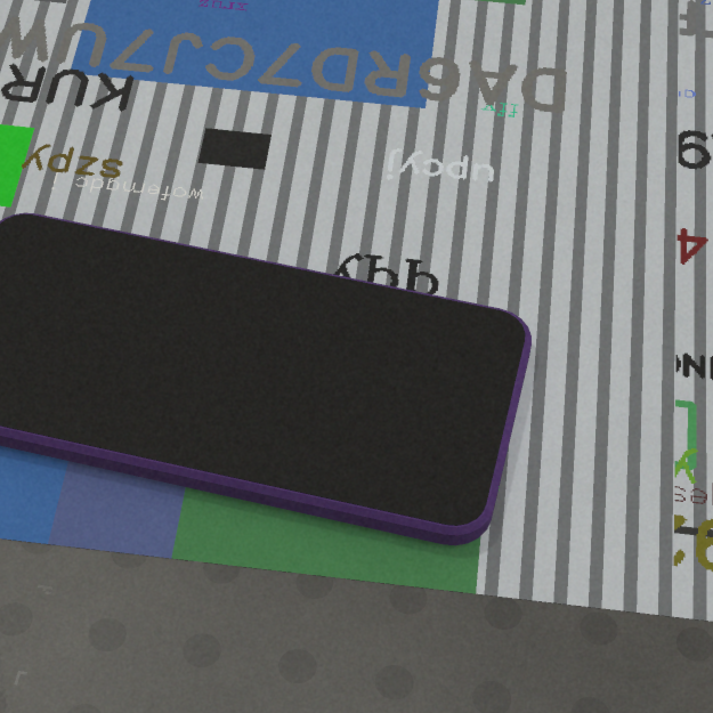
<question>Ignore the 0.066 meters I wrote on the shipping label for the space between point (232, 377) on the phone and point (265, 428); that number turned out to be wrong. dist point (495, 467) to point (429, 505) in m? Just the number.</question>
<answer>0.022</answer>
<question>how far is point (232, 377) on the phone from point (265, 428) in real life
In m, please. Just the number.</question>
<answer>0.019</answer>
